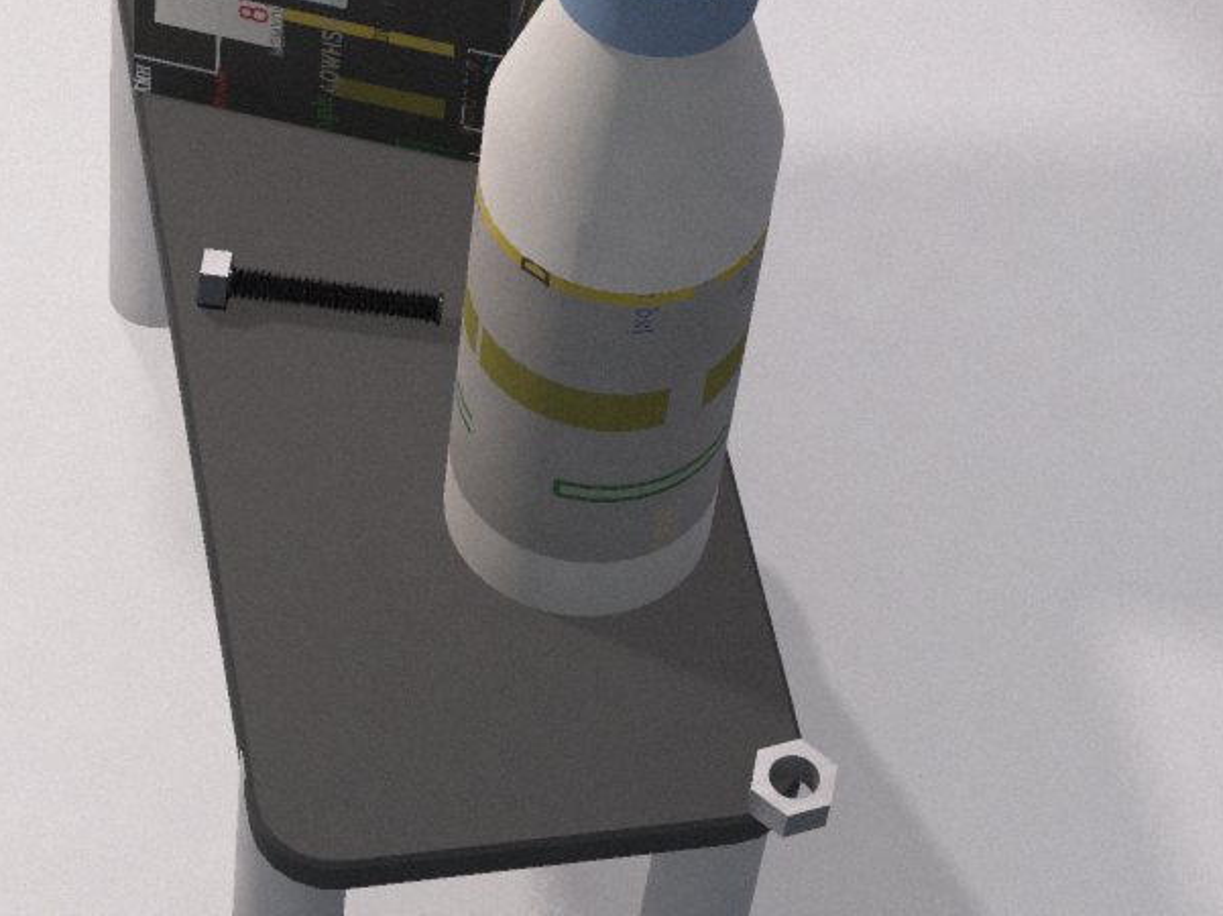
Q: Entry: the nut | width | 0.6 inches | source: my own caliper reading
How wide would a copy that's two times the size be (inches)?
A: 1.2 inches
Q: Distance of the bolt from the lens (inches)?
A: 33.9 inches
